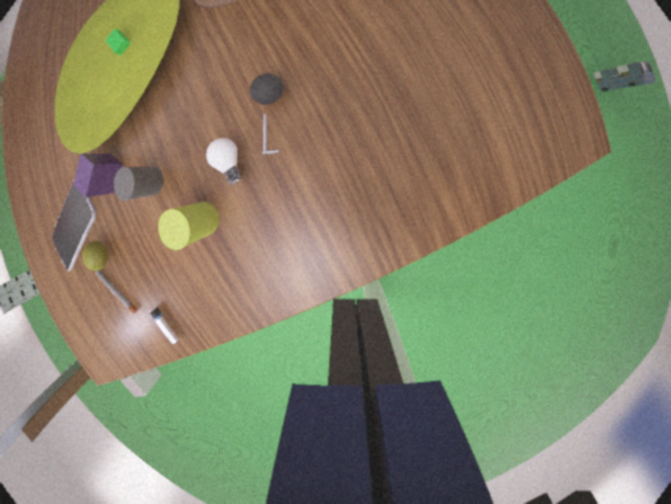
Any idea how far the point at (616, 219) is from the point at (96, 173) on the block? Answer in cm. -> 260.1 cm
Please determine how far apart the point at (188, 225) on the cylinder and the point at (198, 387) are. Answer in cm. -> 186.6 cm
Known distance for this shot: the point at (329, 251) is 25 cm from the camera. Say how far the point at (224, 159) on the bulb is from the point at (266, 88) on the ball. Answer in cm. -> 7.3 cm
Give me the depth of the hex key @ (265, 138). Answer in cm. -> 21.6 cm
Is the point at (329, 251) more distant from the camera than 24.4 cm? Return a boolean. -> true
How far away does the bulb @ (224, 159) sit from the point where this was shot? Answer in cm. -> 20.1 cm
